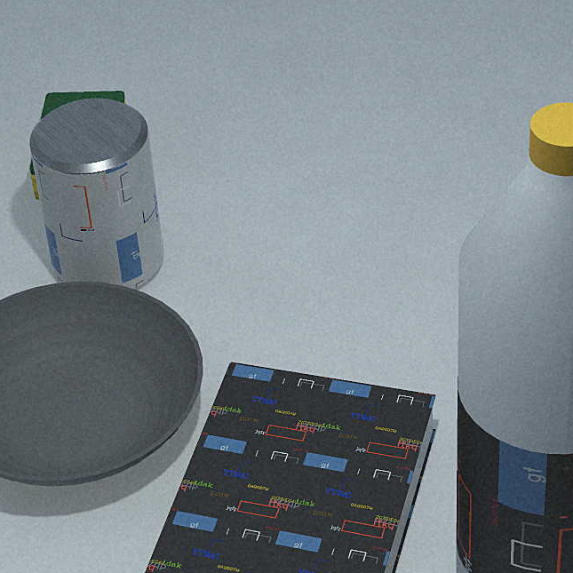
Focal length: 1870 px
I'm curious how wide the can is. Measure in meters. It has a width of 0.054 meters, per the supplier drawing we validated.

0.054 meters

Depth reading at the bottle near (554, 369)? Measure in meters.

about 0.608 meters

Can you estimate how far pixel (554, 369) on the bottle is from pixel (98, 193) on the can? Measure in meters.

about 0.287 meters

